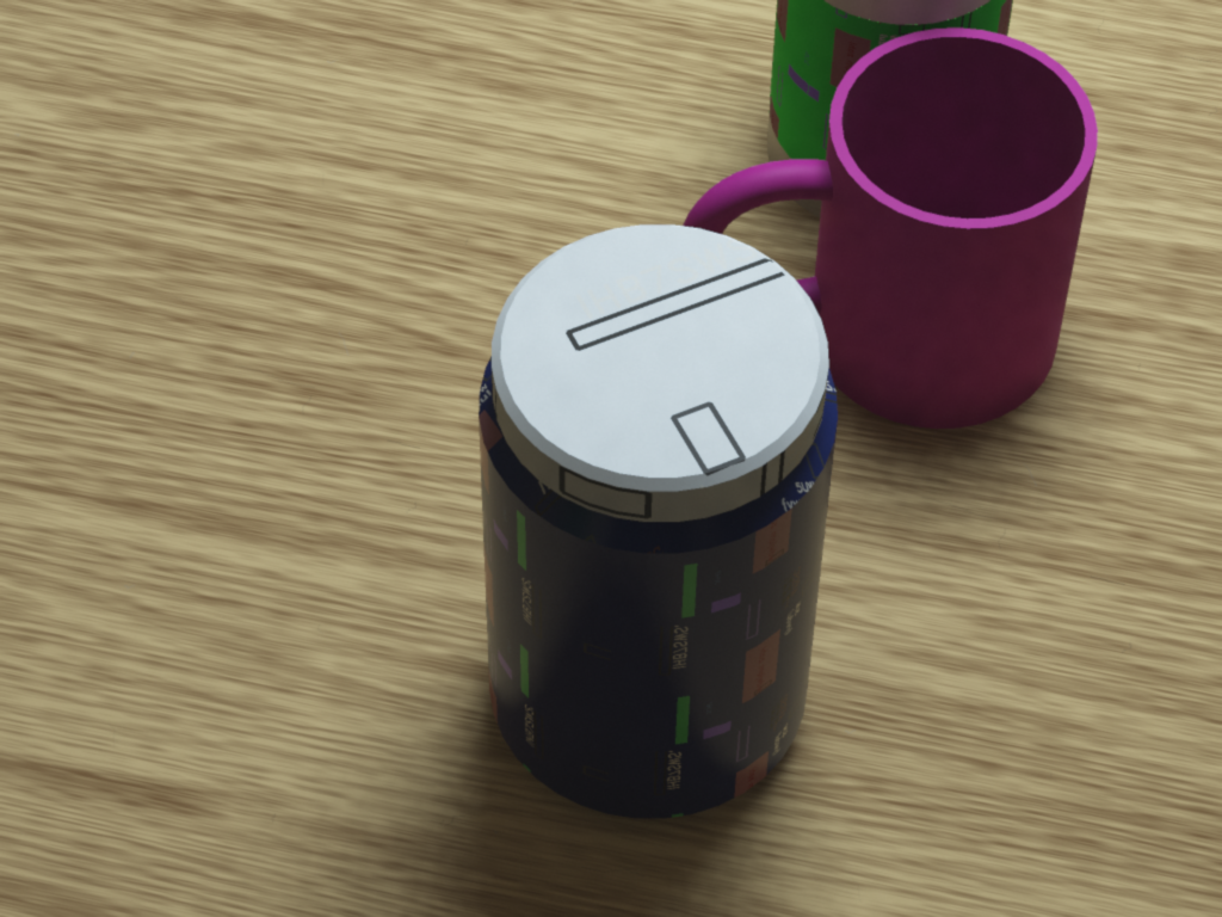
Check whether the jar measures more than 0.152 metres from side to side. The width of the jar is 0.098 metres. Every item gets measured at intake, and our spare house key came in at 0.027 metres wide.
No.
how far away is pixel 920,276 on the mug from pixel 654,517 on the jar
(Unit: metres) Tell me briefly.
Straight line: 0.198 metres.
